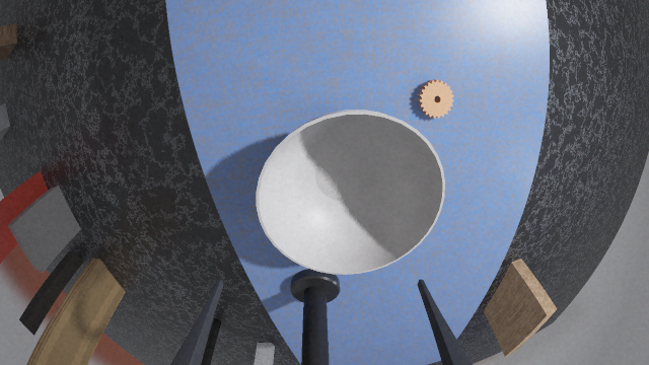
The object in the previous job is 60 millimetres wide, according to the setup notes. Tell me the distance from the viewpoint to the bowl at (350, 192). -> 318 millimetres
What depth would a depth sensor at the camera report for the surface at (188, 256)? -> 1246 millimetres
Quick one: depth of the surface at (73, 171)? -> 946 millimetres
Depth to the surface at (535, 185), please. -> 1079 millimetres
